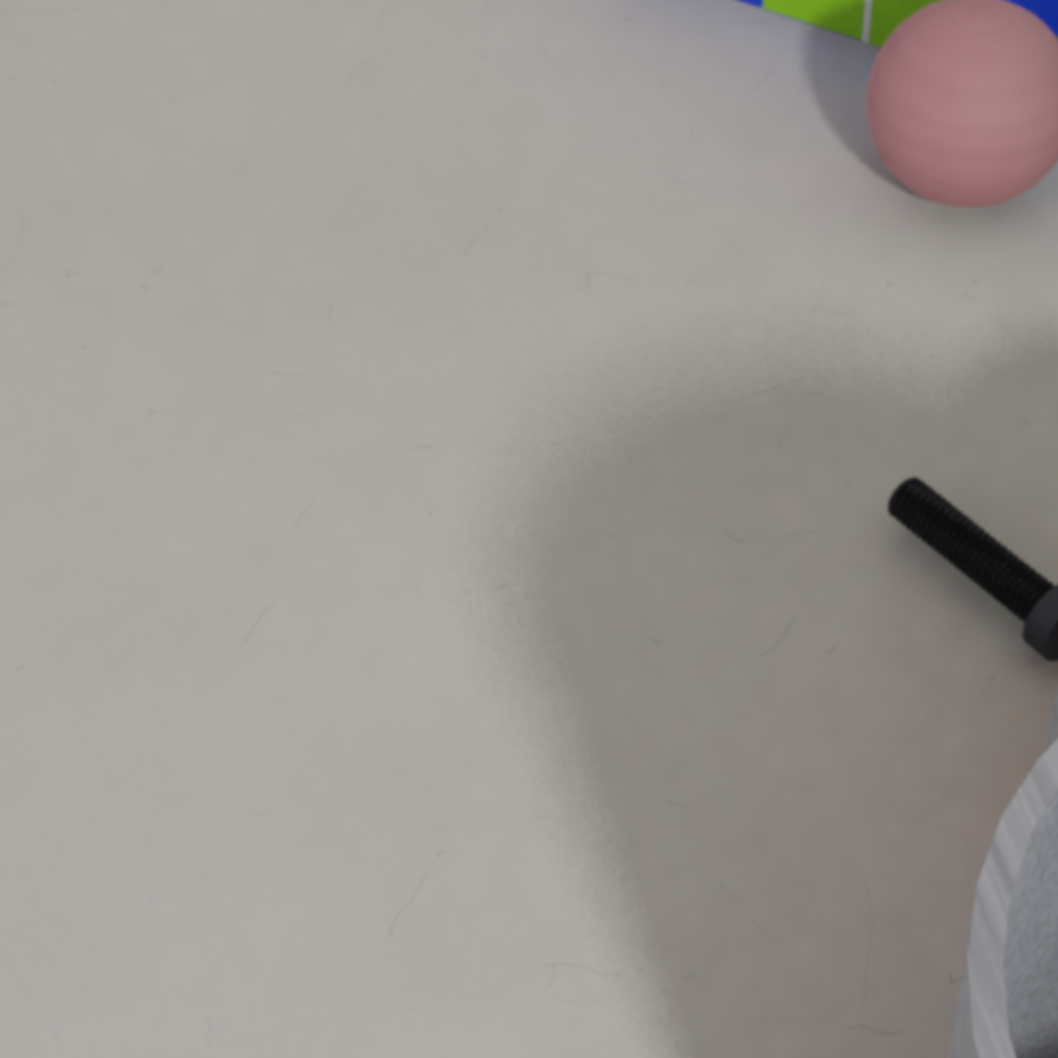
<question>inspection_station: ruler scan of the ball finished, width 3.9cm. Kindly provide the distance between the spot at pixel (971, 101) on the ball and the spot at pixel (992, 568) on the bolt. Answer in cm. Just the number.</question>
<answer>9.8</answer>
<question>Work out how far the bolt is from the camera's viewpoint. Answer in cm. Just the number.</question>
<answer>38.3</answer>
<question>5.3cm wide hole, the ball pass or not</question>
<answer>yes</answer>
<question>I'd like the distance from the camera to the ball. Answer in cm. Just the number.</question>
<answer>43.5</answer>
